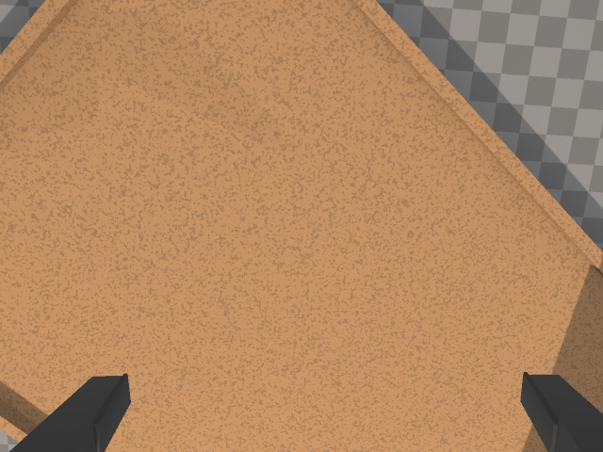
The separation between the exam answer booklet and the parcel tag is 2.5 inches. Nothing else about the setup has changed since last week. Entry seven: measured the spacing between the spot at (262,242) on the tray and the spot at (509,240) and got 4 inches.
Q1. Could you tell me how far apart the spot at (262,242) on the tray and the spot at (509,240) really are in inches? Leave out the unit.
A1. 4

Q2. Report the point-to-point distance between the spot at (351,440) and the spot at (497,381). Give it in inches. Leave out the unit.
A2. 2.8

